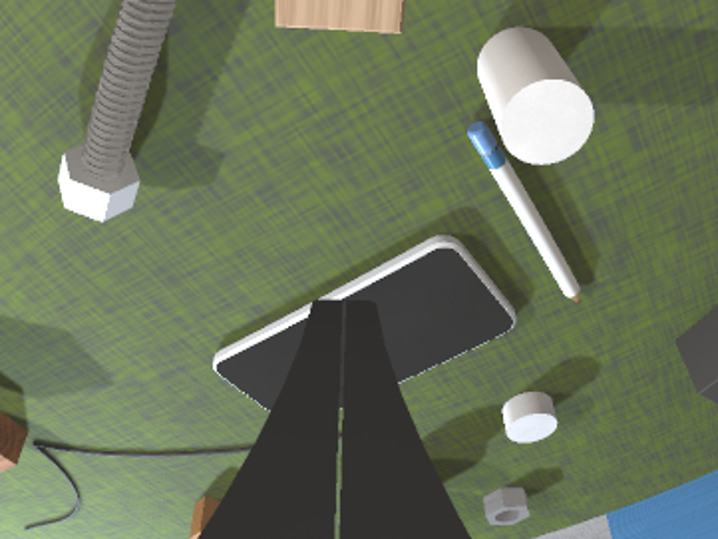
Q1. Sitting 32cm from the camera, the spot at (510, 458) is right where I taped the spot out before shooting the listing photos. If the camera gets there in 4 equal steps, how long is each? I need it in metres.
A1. 0.08

